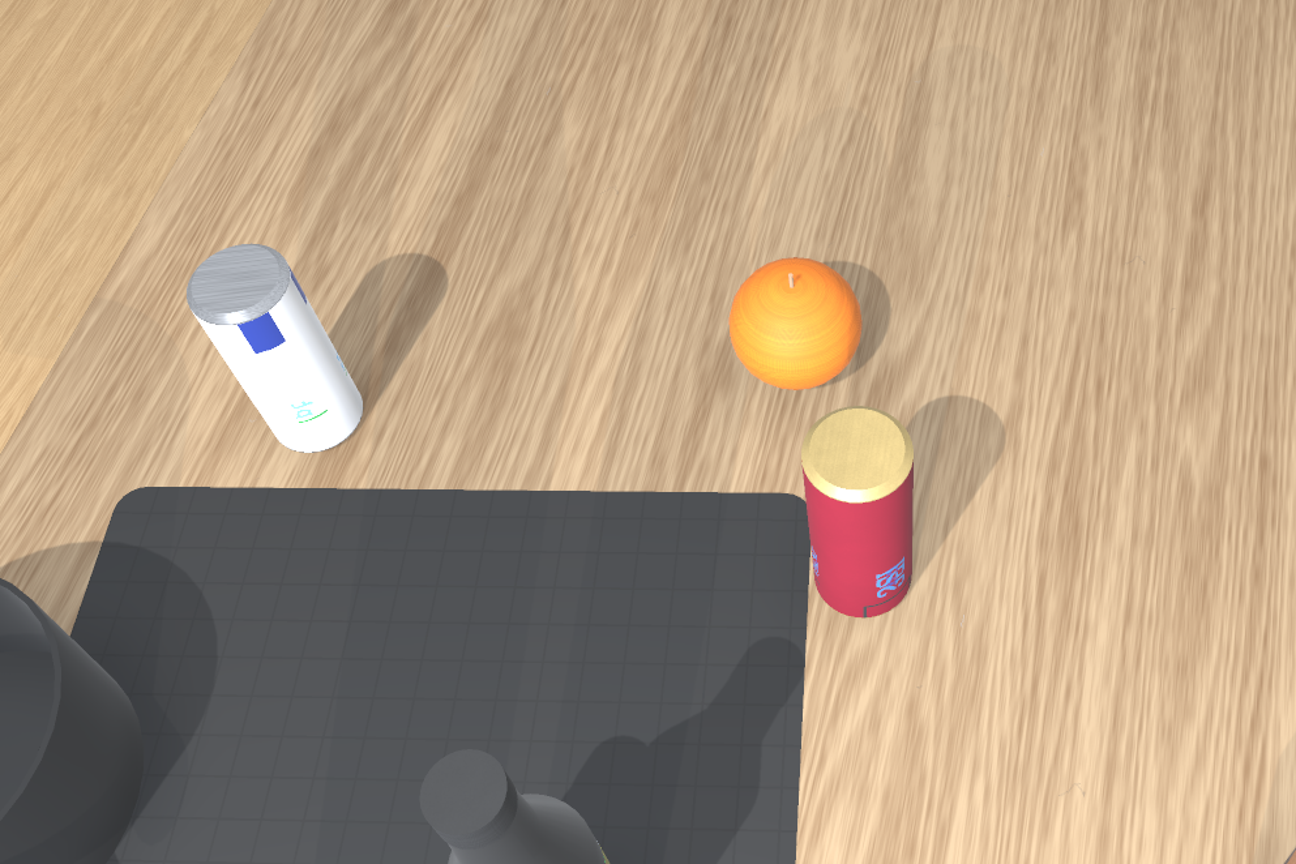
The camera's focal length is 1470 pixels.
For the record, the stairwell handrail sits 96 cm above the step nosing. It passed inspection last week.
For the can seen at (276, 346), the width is 5 cm.
